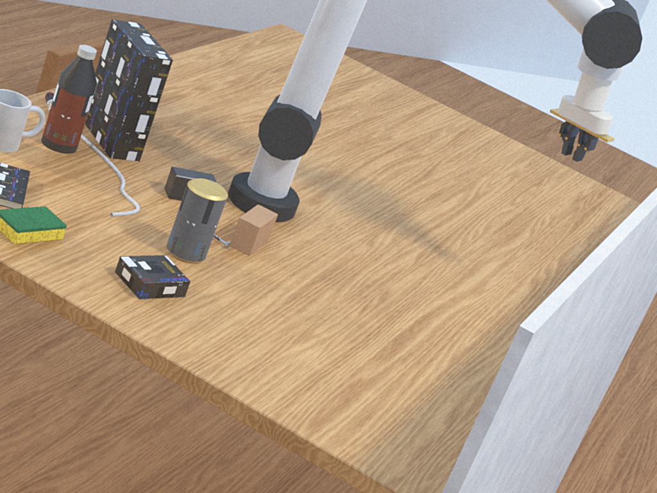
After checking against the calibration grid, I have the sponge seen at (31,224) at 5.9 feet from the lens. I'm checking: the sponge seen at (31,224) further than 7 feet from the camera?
no

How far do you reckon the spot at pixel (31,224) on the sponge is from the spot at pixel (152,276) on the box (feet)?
0.5 feet

